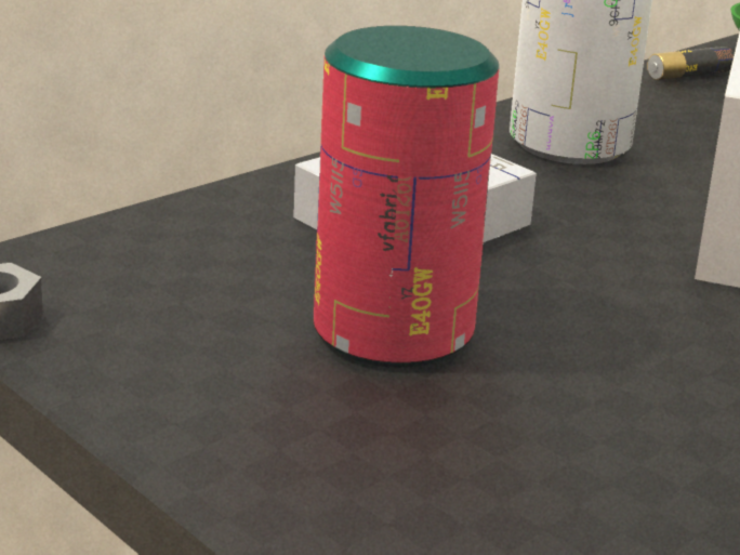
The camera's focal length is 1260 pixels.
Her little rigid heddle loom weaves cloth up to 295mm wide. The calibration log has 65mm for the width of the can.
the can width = 65mm
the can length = 135mm
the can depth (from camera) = 469mm
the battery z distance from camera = 890mm
